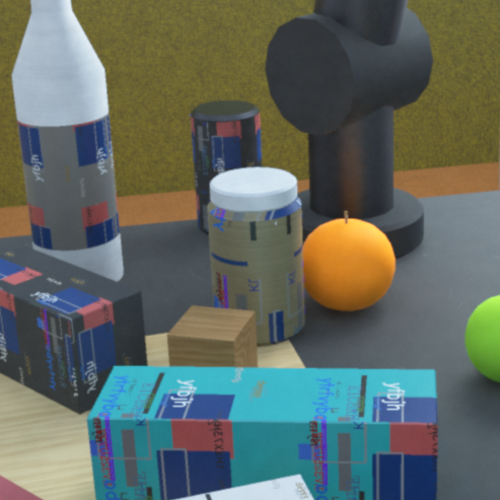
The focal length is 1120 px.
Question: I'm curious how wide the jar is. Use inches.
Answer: It's about 2.7 inches across.

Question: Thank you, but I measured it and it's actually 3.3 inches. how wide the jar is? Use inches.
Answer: 3.3 inches

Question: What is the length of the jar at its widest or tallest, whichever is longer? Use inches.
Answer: It's 6.5 inches long.

